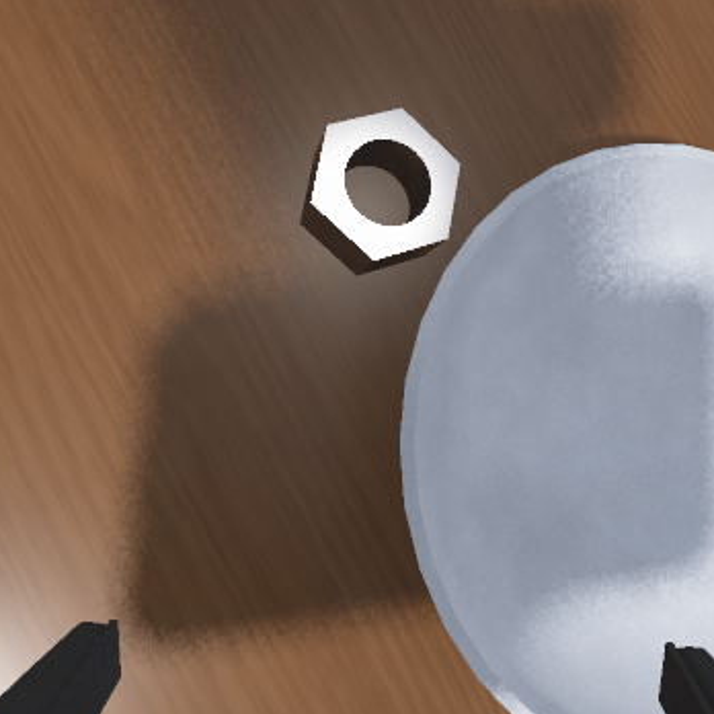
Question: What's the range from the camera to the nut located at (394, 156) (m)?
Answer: 0.165 m.

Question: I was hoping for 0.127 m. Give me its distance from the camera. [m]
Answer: 0.165 m.

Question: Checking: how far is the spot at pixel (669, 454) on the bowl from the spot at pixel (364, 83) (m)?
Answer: 0.124 m.

